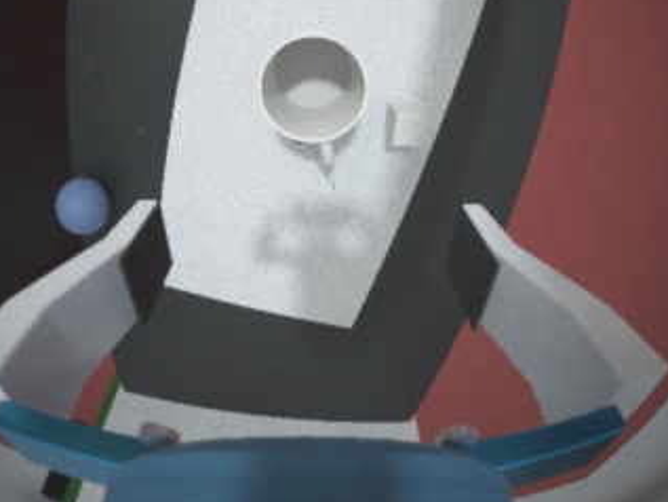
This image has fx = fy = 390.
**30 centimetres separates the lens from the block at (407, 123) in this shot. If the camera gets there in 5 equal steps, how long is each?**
6 centimetres.

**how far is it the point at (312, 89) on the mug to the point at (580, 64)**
128.1 centimetres.

